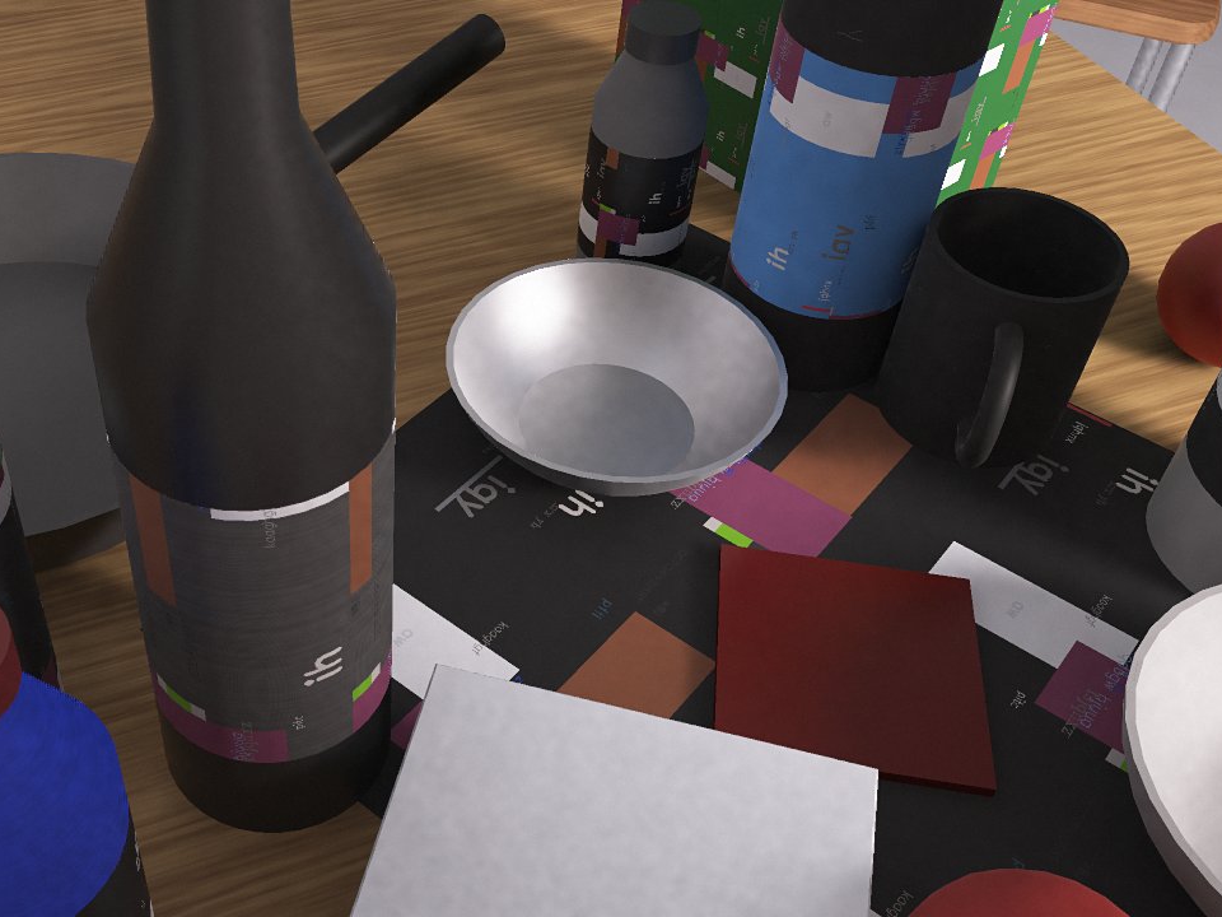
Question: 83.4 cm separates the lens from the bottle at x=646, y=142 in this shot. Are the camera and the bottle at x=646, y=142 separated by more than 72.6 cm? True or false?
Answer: True

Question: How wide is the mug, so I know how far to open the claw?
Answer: 9.9 cm

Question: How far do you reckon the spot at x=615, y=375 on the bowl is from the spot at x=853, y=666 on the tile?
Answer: 23.5 cm

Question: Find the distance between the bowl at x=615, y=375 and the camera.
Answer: 85.5 cm

